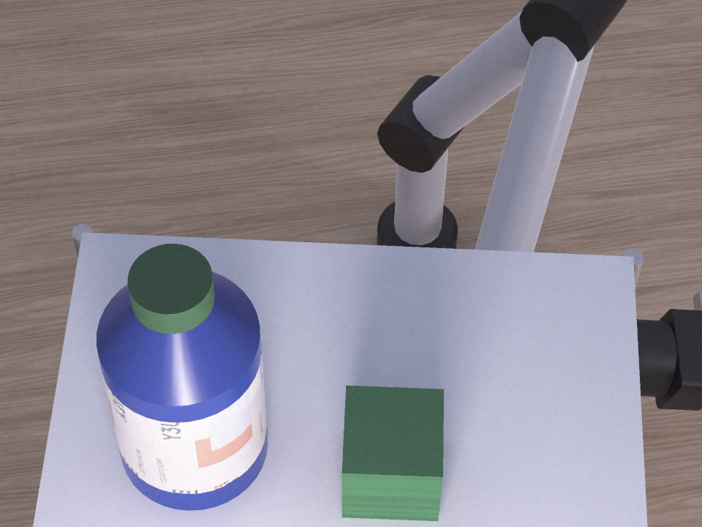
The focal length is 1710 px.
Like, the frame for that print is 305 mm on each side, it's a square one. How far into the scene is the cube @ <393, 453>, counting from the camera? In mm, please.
662
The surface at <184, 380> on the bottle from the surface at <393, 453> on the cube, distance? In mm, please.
94
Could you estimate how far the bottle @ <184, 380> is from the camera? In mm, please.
616
